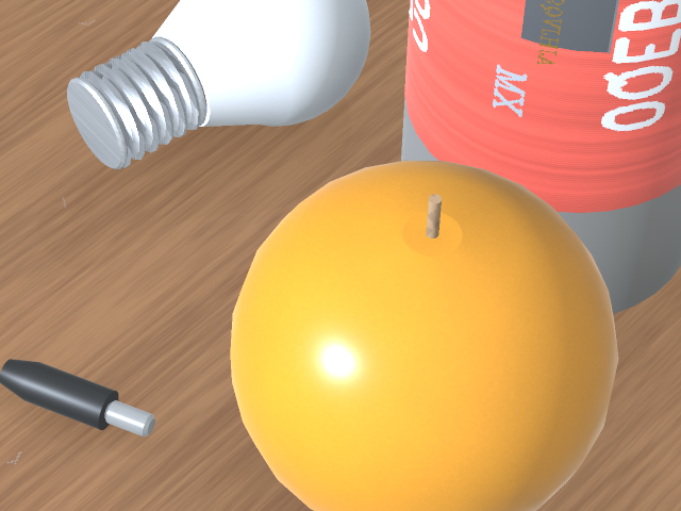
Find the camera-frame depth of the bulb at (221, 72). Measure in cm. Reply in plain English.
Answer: 42.8 cm.
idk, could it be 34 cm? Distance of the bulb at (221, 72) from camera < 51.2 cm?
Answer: yes
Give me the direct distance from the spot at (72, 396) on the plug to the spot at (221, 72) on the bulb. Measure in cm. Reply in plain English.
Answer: Around 9 cm.
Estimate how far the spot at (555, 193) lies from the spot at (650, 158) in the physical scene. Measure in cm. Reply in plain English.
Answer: About 2.2 cm.
